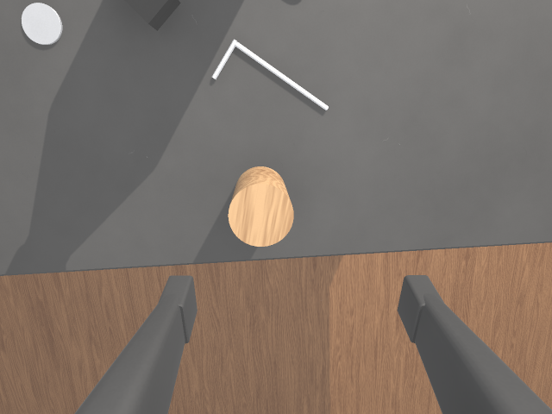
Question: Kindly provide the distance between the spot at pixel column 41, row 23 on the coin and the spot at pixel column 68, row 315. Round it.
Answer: 0.95 meters.

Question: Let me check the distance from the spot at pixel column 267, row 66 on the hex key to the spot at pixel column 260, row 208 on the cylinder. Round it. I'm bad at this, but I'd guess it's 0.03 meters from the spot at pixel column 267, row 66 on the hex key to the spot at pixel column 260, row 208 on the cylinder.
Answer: 0.1 meters.

